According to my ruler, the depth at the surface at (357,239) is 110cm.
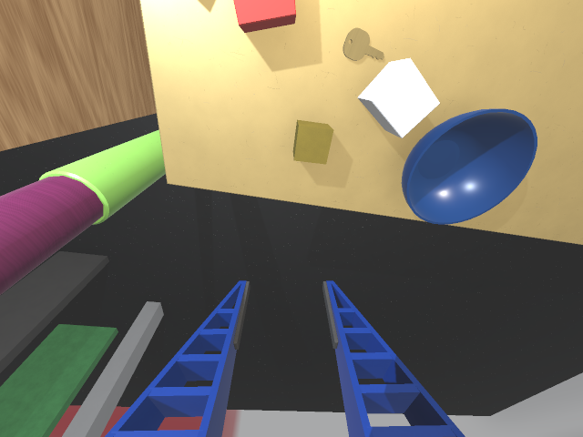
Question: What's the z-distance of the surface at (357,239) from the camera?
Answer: The distance from the camera to the surface at (357,239) is 110cm.

